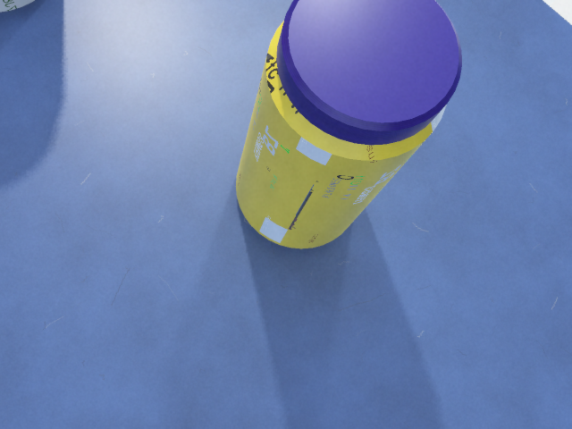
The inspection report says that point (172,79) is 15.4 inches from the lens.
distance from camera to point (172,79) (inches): 15.4
